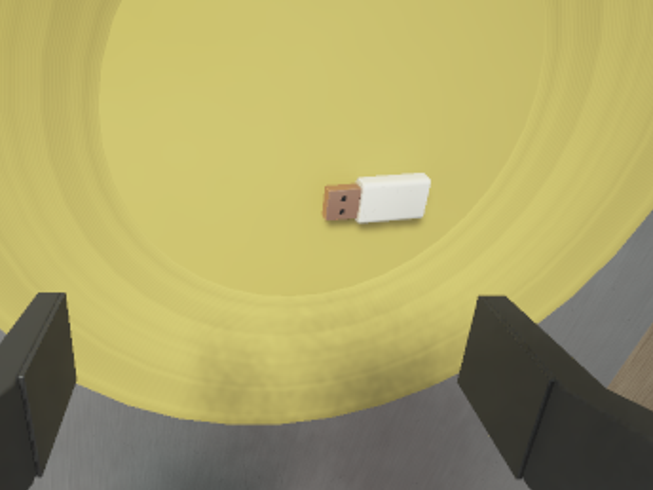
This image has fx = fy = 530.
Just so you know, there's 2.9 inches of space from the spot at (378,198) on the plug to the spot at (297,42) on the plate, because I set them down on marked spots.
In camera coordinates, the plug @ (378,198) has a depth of 9.2 inches.
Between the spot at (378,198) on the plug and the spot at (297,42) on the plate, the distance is 2.9 inches.
